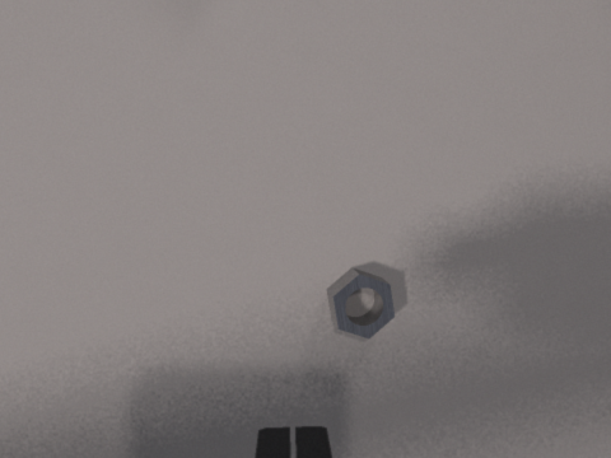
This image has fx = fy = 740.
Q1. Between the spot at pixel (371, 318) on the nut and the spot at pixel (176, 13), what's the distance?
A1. 11.5 centimeters

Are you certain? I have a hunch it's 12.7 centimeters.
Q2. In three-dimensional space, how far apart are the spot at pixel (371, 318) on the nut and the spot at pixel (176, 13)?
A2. 11.5 centimeters

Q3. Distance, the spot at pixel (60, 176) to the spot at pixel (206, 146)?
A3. 4.5 centimeters

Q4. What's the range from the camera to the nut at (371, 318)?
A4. 24.3 centimeters

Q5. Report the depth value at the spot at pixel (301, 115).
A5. 23.4 centimeters

